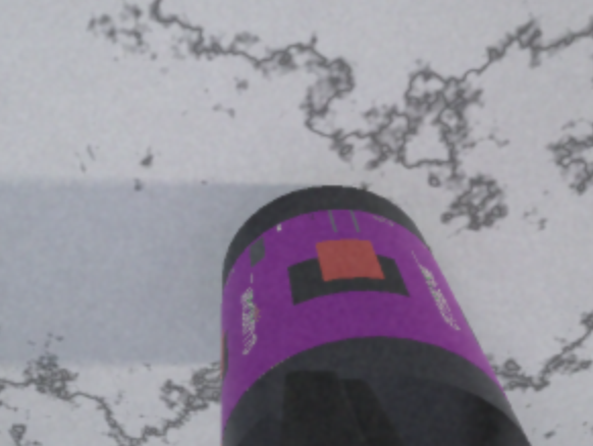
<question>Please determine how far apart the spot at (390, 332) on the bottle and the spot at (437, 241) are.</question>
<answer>About 74 mm</answer>
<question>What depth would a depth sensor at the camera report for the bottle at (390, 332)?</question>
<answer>About 139 mm</answer>
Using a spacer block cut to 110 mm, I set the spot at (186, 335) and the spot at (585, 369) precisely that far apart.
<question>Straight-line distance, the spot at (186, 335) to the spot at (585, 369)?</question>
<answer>110 mm</answer>
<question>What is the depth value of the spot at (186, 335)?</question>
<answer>About 208 mm</answer>
